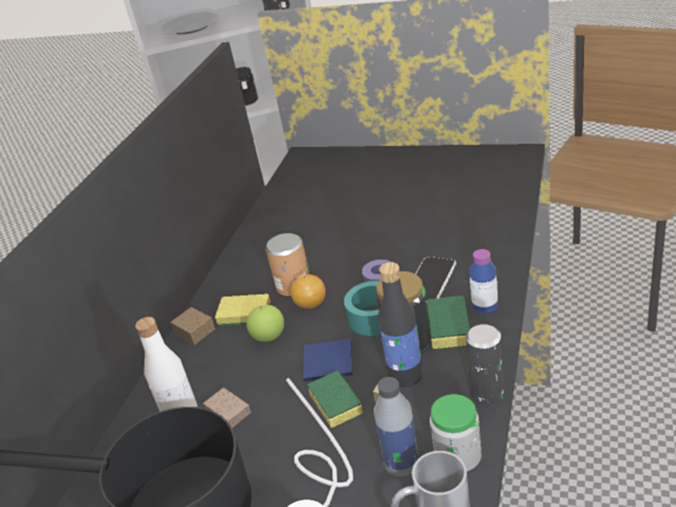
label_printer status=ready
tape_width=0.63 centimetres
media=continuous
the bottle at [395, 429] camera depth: 110.2 centimetres
